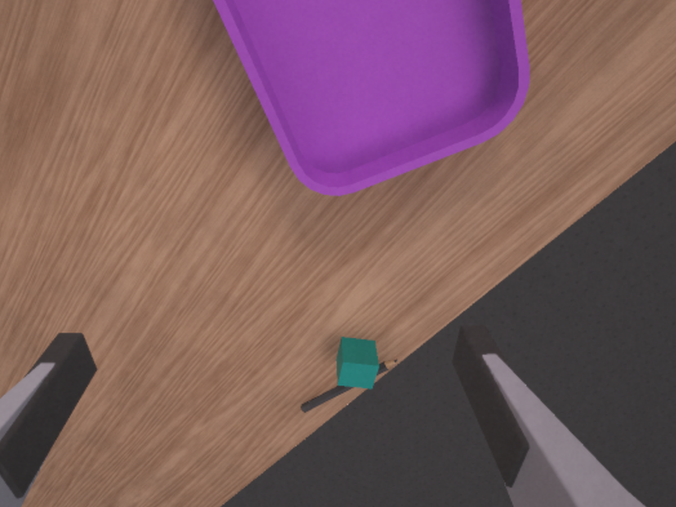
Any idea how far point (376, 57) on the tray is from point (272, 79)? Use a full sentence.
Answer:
In the real scene, point (376, 57) on the tray and point (272, 79) are separated by 51 millimetres, point to point.
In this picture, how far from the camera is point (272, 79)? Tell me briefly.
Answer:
The range from the camera to point (272, 79) is 199 millimetres.
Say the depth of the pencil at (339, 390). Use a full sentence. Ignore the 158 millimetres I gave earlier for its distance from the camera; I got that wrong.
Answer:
The camera is separated from the pencil at (339, 390) by 307 millimetres.
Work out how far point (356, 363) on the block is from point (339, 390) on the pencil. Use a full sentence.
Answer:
The 3D distance between point (356, 363) on the block and point (339, 390) on the pencil comes to 52 millimetres.
